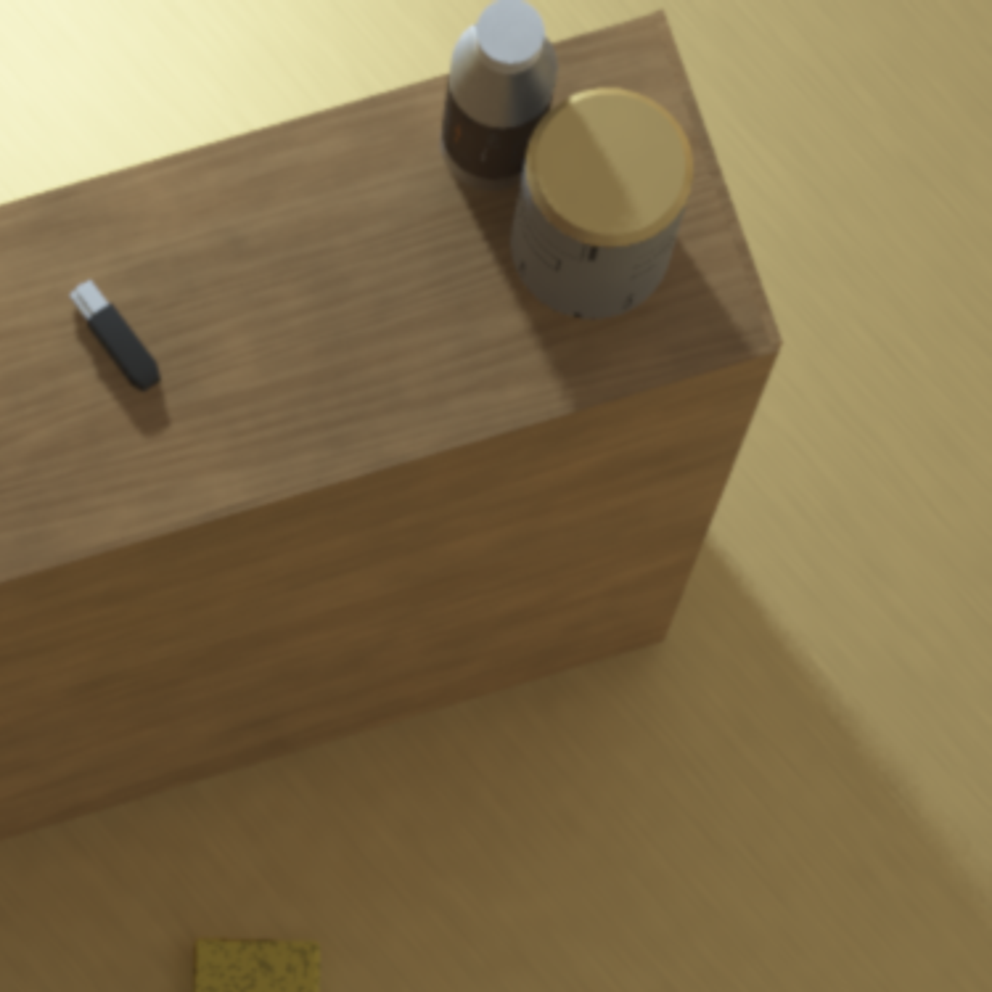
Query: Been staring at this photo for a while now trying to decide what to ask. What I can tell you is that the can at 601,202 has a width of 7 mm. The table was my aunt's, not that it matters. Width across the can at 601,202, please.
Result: Roughly 7 cm. The 7 mm figure must have the wrong number or unit.
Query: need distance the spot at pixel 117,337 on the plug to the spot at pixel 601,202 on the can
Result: About 24 cm.
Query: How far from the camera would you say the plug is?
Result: Looks like 206 cm.
